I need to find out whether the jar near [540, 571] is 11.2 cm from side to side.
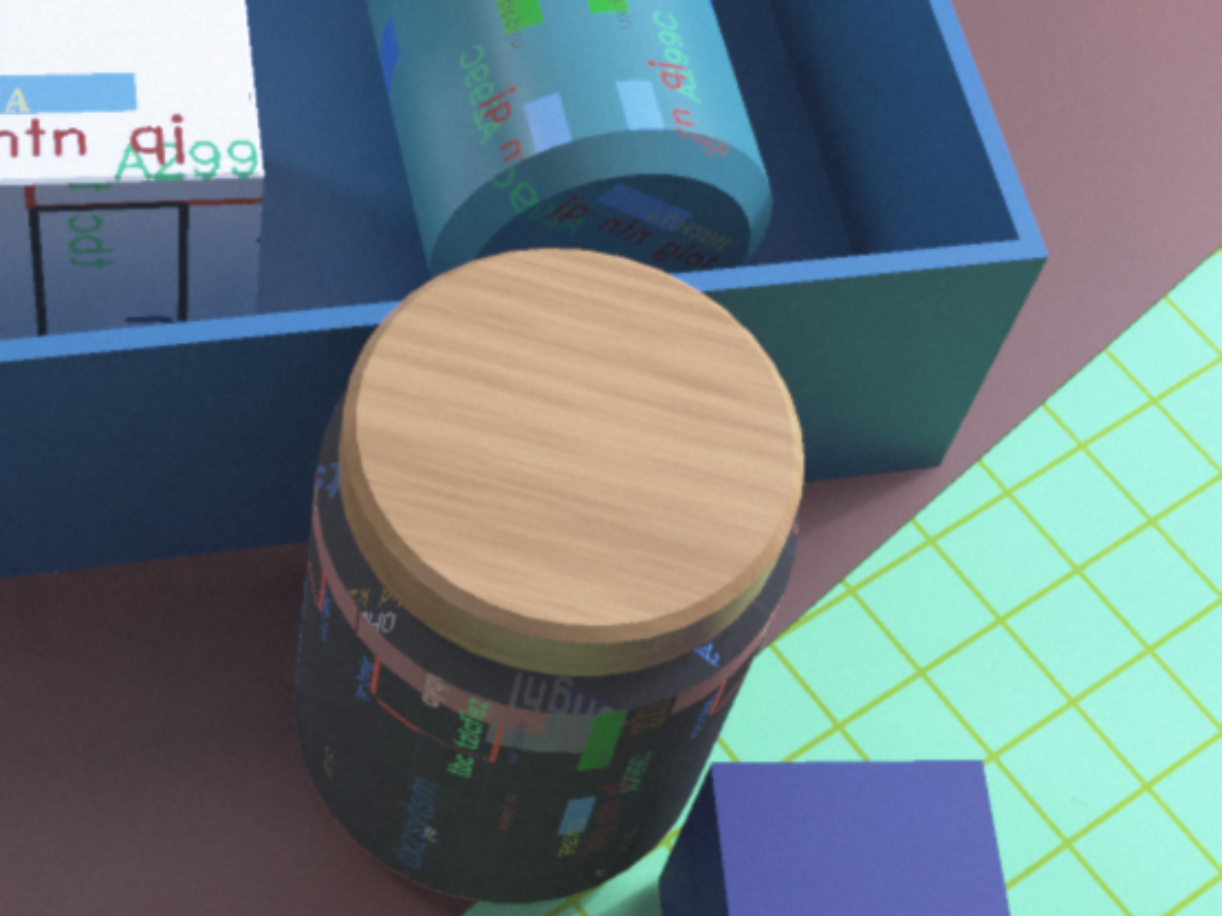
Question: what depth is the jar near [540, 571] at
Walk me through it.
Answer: Real size ≈ 7.7 cm
Edges: (310, 553), (779, 601)
Size in pixels = √((779 - 310)² + (601 - 553)²) = 471 px
Focal length ≈ 2420 px
Distance from the camera = focal length · real size / size in pixels = 2420 · 7.7 / 471 = 39.6 cm
